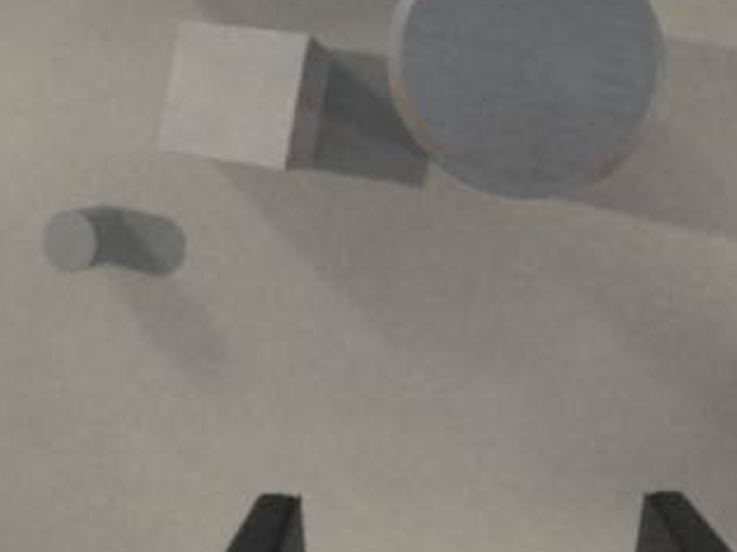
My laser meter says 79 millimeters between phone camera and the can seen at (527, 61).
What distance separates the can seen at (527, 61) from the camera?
79 millimeters.
